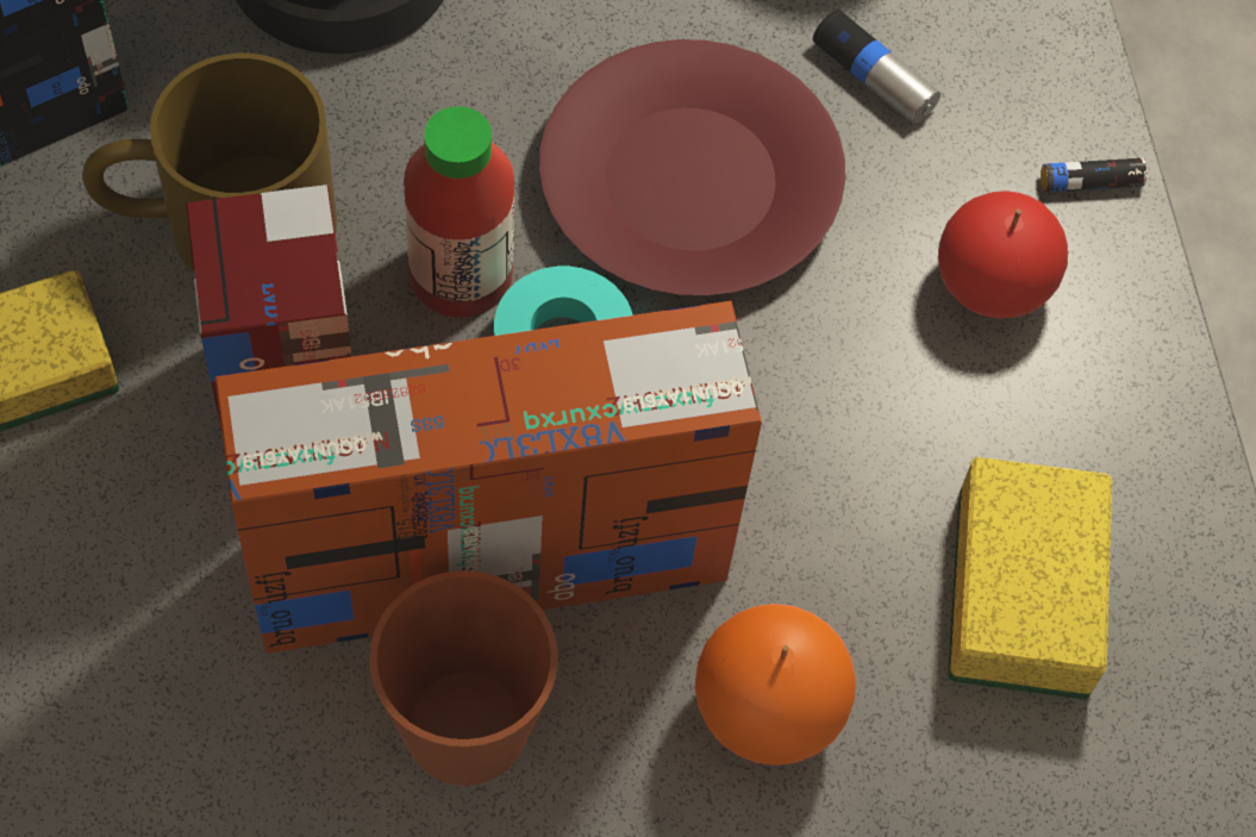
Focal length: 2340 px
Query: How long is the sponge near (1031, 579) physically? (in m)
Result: Around 0.1 m, longest side.
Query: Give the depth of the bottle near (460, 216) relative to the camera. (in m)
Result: Close to 1.06 m.
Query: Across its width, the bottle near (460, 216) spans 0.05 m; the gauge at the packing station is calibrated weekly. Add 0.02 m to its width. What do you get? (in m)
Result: Going by the figure you gave, it's 0.07 m.
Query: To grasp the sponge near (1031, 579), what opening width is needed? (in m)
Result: 0.07 m
